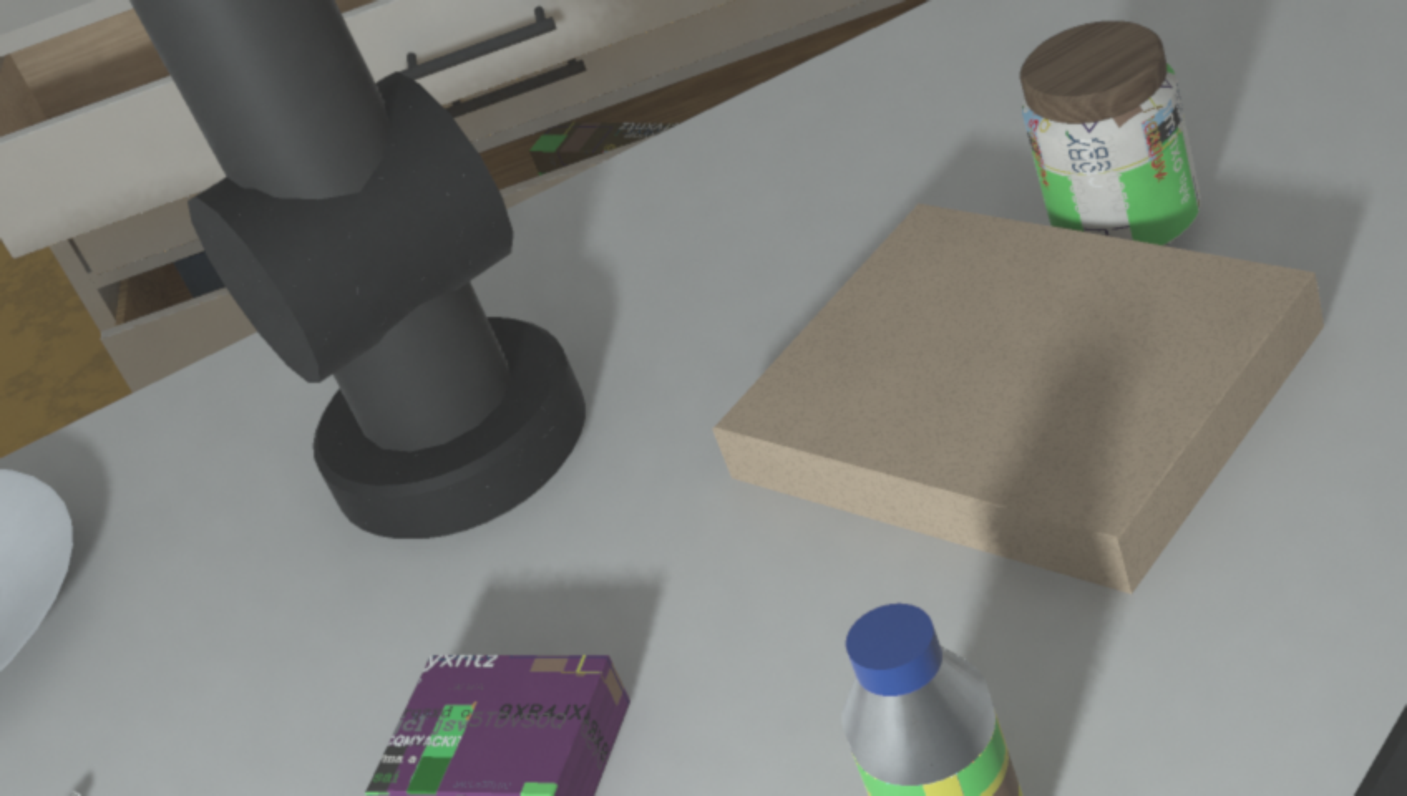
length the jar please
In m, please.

0.102 m.

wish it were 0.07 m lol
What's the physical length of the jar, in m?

0.102 m.

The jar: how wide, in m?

0.07 m.

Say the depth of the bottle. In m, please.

0.718 m.

